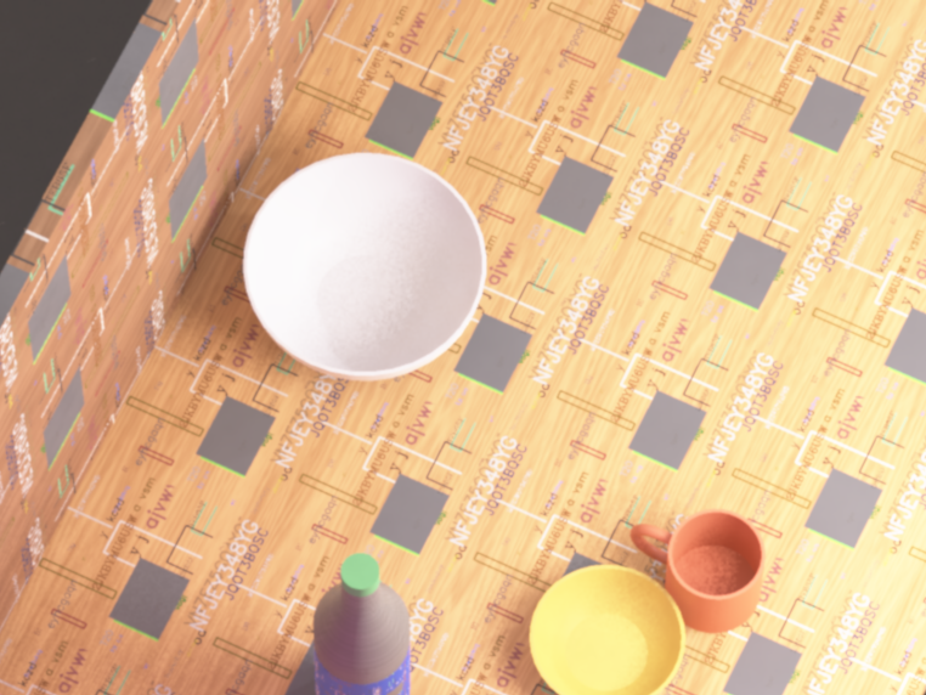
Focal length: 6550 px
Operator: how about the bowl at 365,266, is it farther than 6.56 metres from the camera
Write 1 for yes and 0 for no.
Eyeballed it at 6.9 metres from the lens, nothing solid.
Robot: 0
